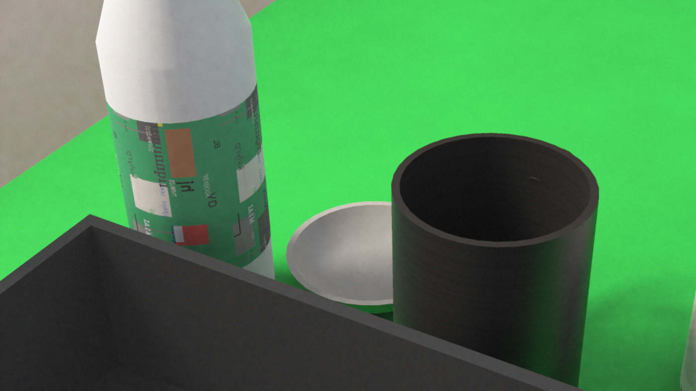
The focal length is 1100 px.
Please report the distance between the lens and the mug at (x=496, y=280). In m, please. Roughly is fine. Around 0.37 m.
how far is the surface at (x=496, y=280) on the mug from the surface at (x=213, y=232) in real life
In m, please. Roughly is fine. Just about 0.13 m.
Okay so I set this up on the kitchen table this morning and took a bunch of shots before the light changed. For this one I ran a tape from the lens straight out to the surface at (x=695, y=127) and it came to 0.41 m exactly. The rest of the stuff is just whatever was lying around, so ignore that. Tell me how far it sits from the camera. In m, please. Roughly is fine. The answer is 0.41 m.
